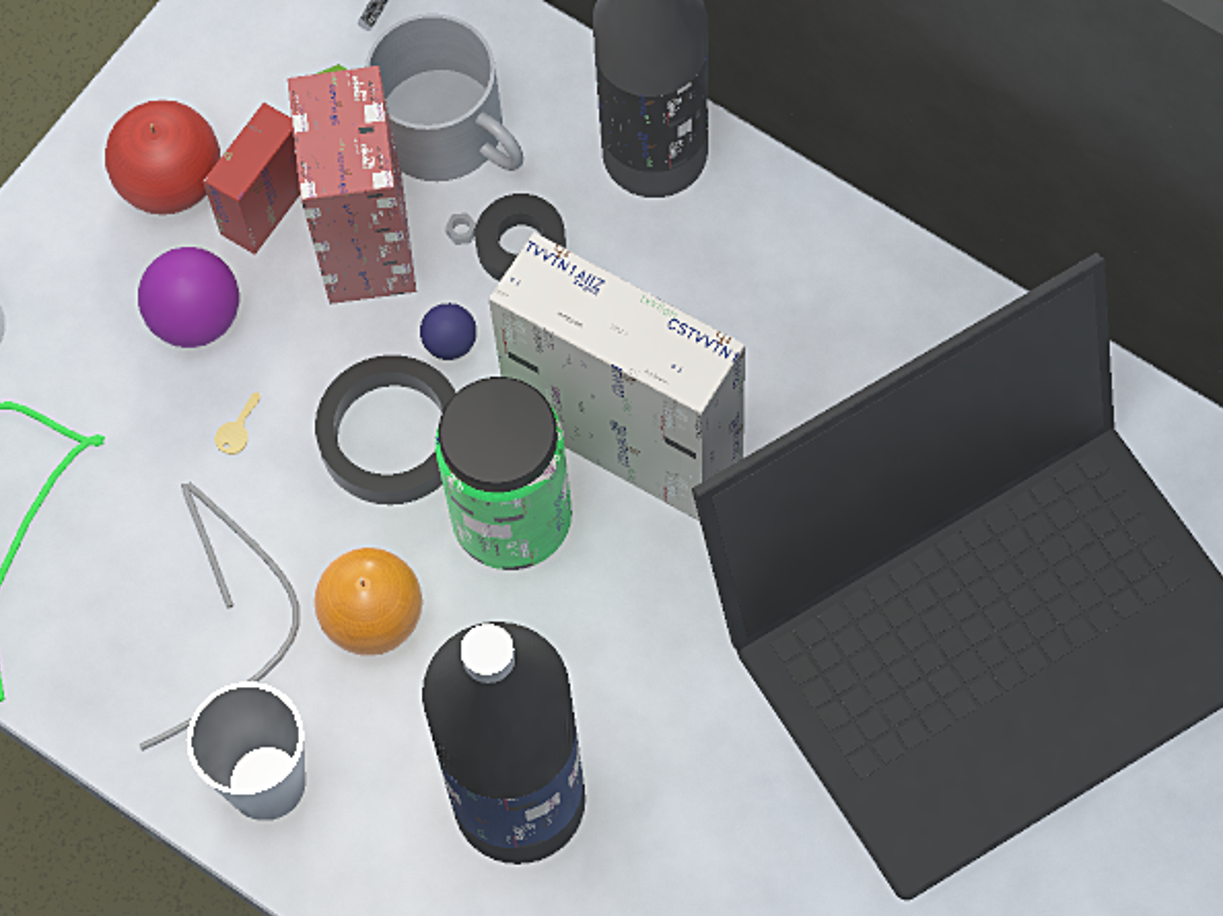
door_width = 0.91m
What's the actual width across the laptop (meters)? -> approximately 0.3m
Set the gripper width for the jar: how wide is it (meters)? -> approximately 0.08m
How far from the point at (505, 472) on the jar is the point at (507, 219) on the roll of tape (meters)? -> approximately 0.28m
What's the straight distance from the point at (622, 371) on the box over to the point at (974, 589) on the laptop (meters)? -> approximately 0.3m
